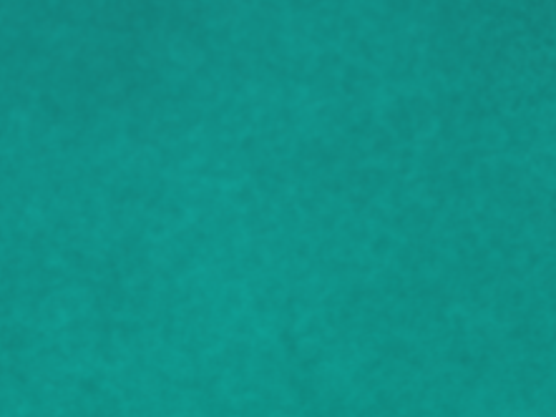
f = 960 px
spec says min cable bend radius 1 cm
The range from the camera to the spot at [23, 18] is 9.8 cm.
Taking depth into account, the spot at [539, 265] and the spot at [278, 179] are 3.2 cm apart.
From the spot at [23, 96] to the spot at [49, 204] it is 1.3 cm.
